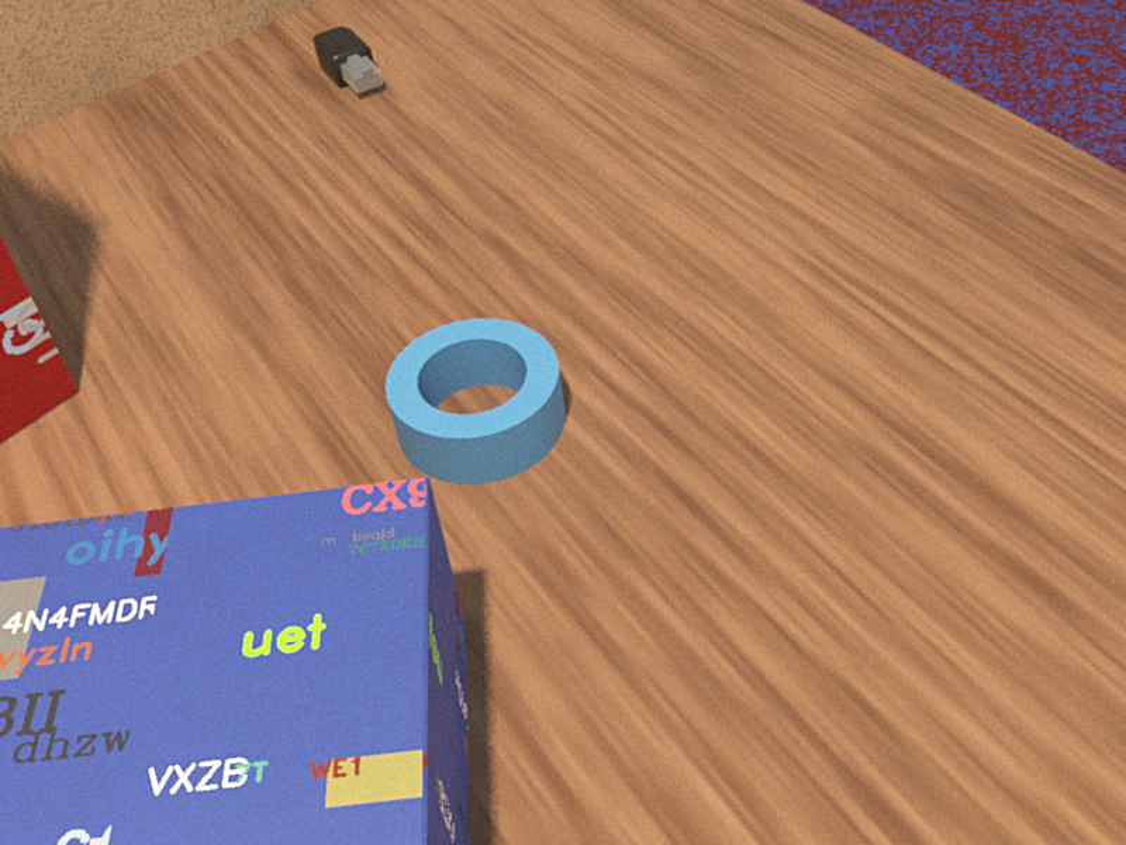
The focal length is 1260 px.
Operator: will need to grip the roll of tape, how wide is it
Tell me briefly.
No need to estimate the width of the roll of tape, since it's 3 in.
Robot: 3 in
